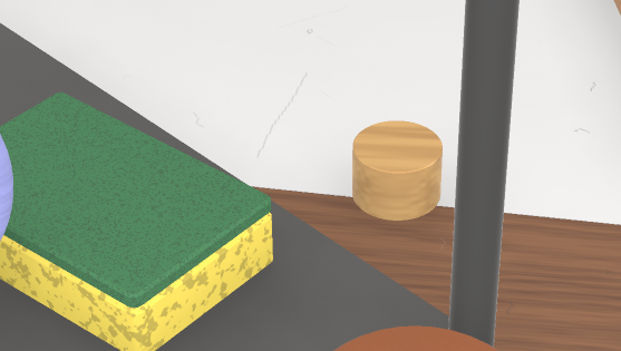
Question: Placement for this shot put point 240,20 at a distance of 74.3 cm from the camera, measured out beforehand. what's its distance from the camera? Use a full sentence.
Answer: The z-distance from the camera to point 240,20 is 74.3 cm.

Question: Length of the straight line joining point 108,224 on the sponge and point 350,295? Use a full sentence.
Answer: The 3D distance between point 108,224 on the sponge and point 350,295 comes to 8.5 cm.

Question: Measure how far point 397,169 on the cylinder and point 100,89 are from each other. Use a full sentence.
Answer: The segment joining point 397,169 on the cylinder and point 100,89 has a length of 13.2 cm.

